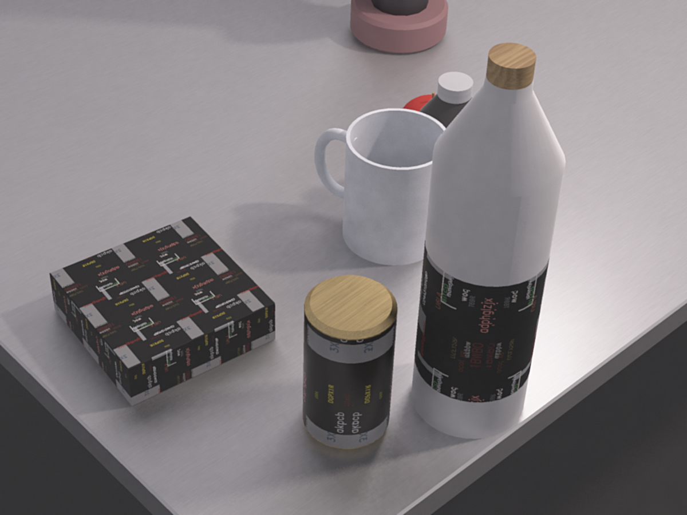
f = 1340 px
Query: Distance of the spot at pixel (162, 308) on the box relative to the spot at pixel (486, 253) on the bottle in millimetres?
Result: about 288 mm
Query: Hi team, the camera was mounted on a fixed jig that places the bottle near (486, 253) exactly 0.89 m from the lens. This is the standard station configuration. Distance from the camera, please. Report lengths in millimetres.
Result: 890 mm
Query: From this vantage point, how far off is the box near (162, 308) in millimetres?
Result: about 1048 mm
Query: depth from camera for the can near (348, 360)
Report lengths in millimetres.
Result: about 932 mm
